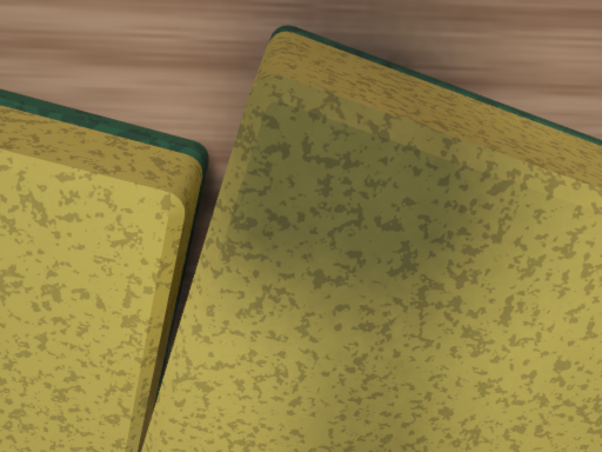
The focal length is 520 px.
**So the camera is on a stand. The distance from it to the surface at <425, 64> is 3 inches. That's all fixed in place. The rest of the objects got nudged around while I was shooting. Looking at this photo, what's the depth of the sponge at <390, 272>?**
Roughly 2.1 inches

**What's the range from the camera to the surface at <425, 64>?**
3 inches

